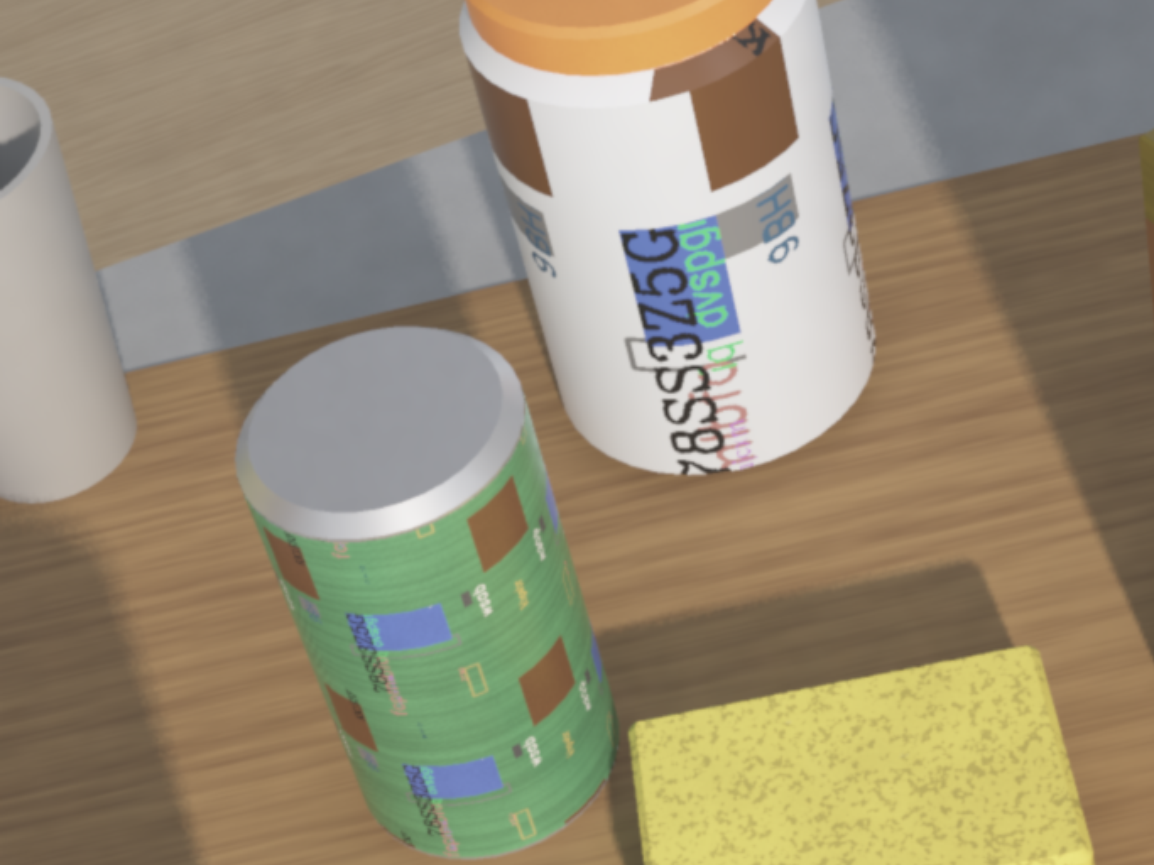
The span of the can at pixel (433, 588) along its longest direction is 0.13 m.
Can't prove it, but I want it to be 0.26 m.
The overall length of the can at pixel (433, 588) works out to 0.13 m.
